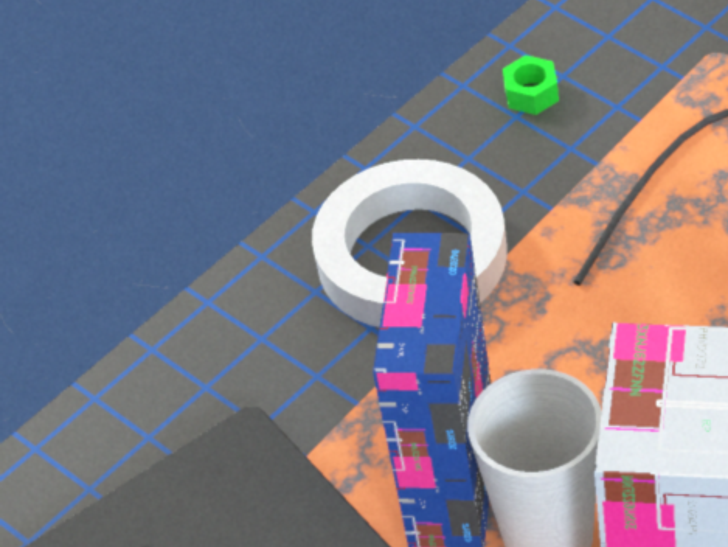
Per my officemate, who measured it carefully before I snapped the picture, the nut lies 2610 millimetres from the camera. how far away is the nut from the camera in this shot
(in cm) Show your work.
Depth = 261.0 cm (as stated)
So the depth is 261.0 cm.
